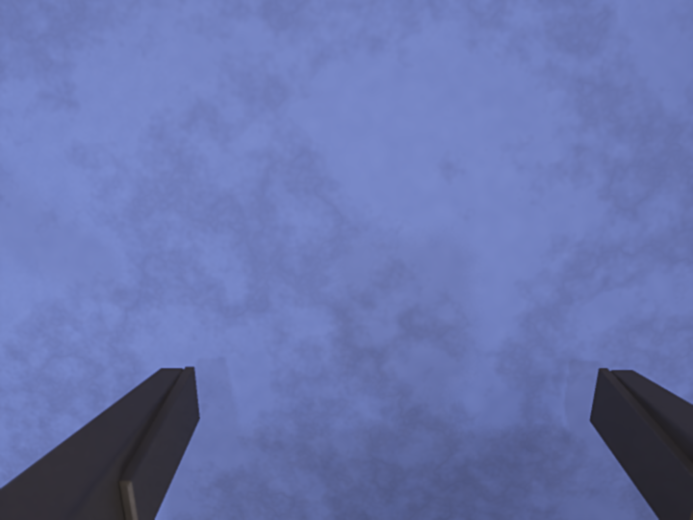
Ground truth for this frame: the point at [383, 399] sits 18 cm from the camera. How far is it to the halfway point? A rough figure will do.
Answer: 9 cm
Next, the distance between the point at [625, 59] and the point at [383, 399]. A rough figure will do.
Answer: 13 cm
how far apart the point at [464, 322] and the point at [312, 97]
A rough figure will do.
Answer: 9 cm
